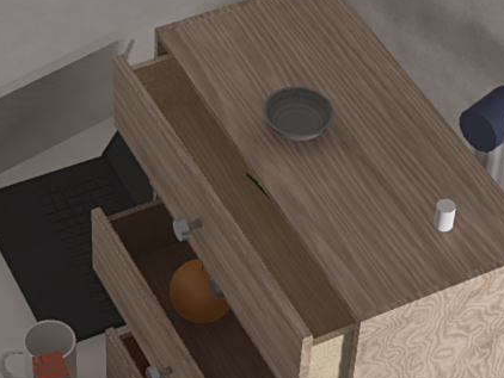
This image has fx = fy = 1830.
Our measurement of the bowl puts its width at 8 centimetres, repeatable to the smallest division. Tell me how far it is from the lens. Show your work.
Actual size = 8.0 cm (your figure)
Endpoints: (263, 113), (333, 113)
Size in the image = 333 - 263 = 70 px
Depth = focal length * actual size / size in the image = 1830 * 8.0 / 70 = 209.1 cm
